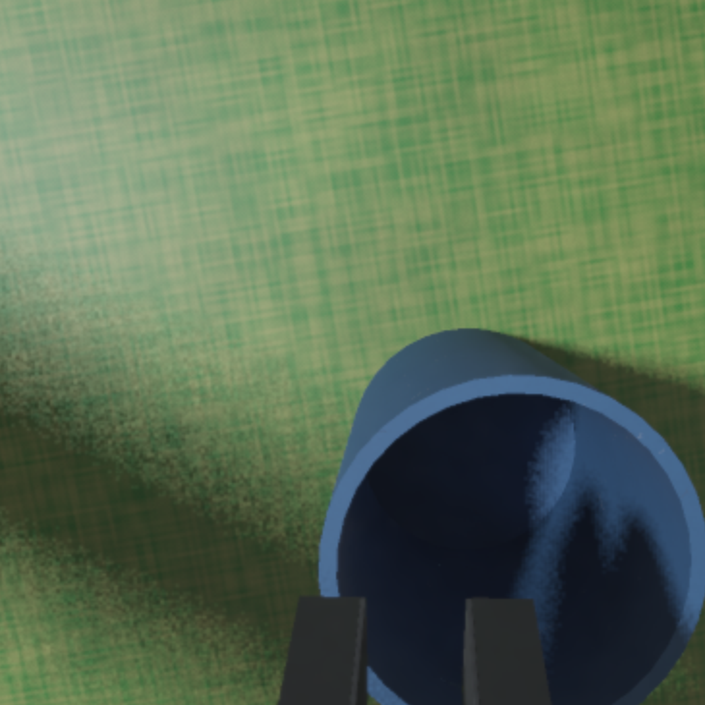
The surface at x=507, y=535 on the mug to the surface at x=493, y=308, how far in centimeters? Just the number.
6.6
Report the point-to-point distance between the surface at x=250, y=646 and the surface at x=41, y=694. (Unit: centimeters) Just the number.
6.3
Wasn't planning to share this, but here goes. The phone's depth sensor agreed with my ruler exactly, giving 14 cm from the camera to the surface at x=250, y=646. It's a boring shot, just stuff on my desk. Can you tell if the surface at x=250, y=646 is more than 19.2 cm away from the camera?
No.
